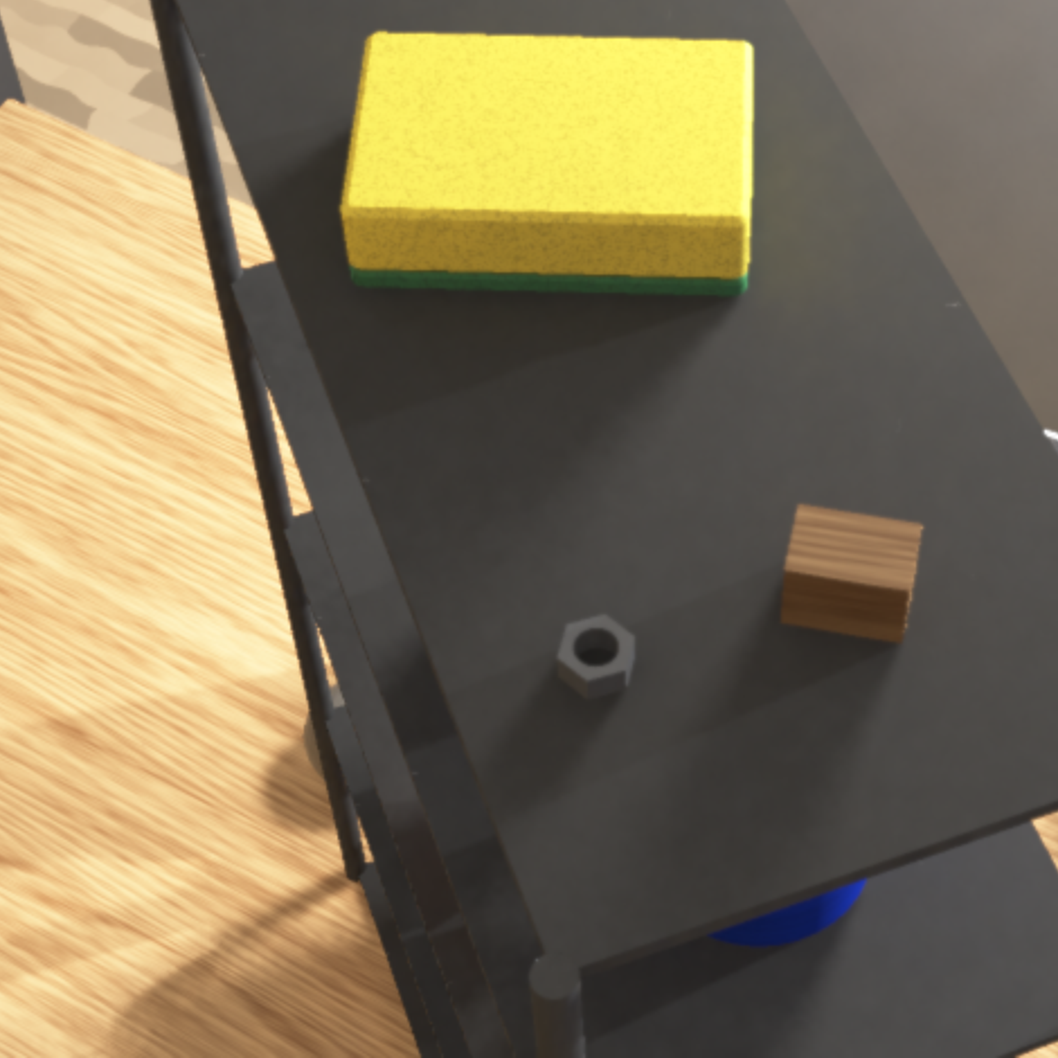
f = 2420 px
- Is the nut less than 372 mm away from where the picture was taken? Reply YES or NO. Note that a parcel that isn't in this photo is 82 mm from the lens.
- NO.
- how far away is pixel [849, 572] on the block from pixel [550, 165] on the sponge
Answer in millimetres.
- 140 mm.
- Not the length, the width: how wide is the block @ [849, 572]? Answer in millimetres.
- 29 mm.
